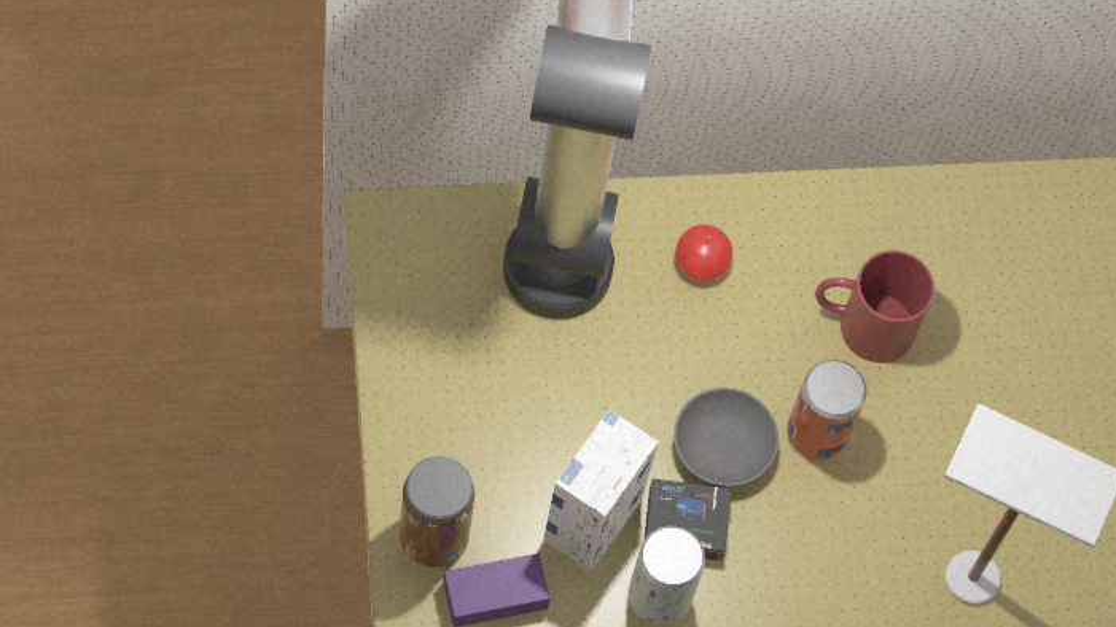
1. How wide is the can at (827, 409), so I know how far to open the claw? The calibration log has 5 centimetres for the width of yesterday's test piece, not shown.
6 centimetres
